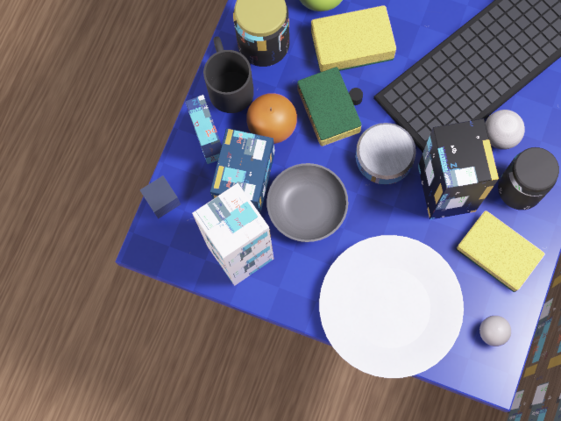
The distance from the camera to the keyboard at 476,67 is 1.42 m.
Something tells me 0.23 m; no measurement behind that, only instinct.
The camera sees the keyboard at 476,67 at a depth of 1.42 m.
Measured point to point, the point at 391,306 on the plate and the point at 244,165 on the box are 0.29 m apart.
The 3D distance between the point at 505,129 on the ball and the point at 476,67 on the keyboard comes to 0.12 m.
